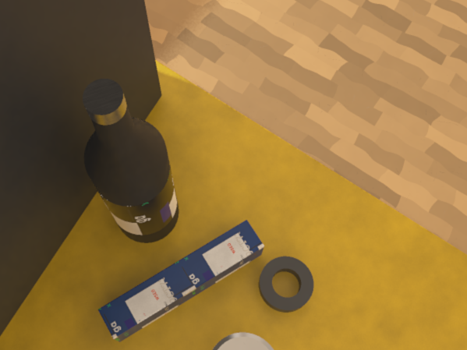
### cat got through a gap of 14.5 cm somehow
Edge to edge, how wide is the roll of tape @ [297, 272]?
6 cm

